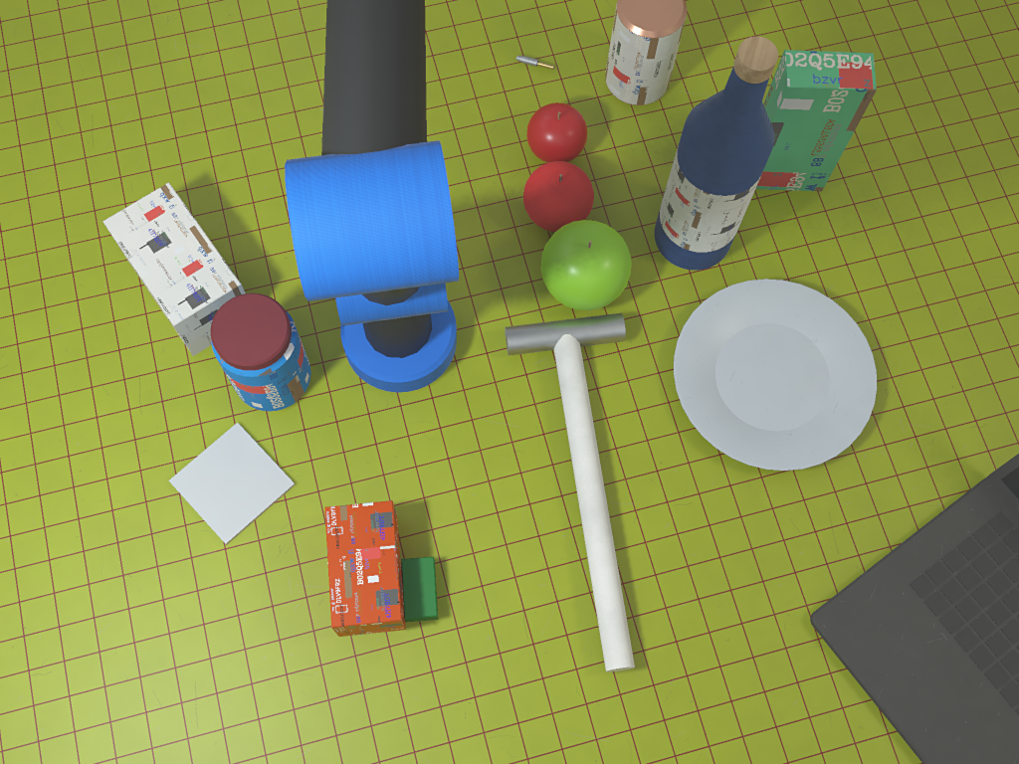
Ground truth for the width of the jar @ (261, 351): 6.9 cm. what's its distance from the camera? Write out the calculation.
Actual span = 6.9 cm (from the question)
Opposite edges: (224, 370), (297, 333)
Apparent span = sqrt((297 - 224)^2 + (370 - 333)^2) = 82 px
Focal length: about 1220 px
Depth = focal length * actual span / apparent span = 1220 * 6.9 / 82 = 102.7 cm
